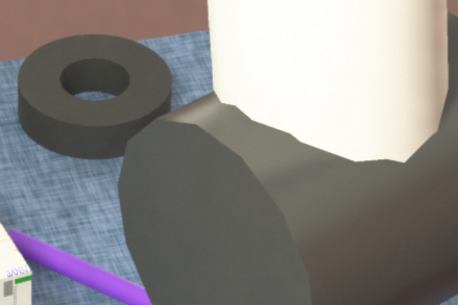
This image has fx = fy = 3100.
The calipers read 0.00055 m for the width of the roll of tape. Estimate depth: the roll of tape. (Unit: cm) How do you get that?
0.00055 m can't be right, so I'll go by the picture.
Physical span ≈ 6.8 cm
Endpoints: (18, 97), (170, 97)
Apparent span = 170 − 18 = 152 px
Distance from the camera = focal length × physical span / apparent span = 3100 × 6.8 / 152 = 138.7 cm
